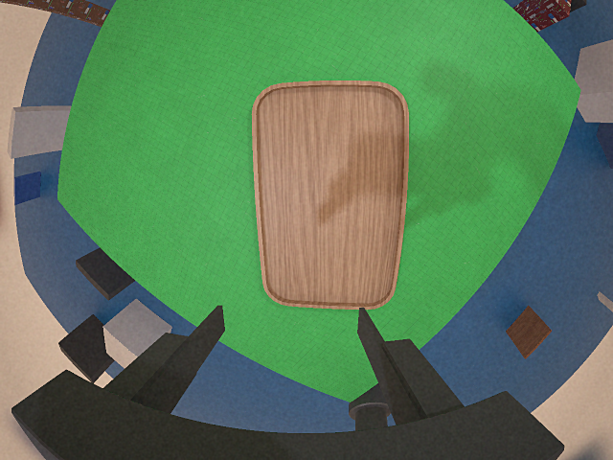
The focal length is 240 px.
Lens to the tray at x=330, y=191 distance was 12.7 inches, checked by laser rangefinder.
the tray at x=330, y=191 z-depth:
12.7 inches.
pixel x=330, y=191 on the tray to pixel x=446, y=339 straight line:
80.9 inches.
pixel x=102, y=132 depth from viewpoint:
13.5 inches.
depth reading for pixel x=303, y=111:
11.6 inches.
